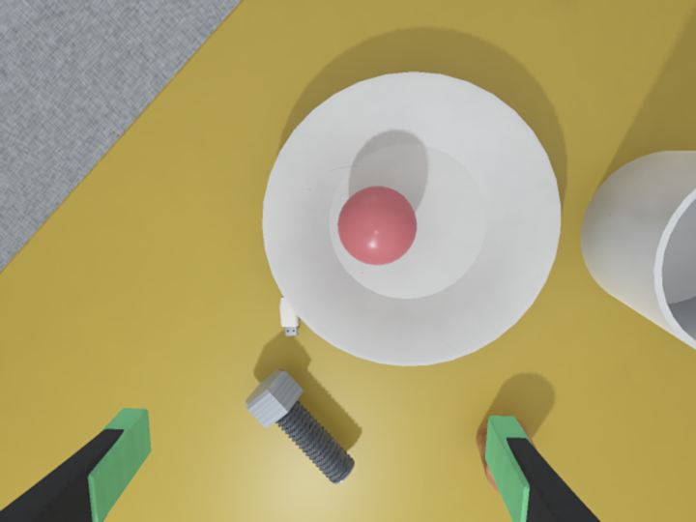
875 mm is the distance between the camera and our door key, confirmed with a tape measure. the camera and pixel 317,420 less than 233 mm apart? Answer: No
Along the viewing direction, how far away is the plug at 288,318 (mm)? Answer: 298 mm
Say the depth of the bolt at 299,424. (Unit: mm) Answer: 297 mm
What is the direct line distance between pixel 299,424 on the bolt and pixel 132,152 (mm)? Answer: 193 mm
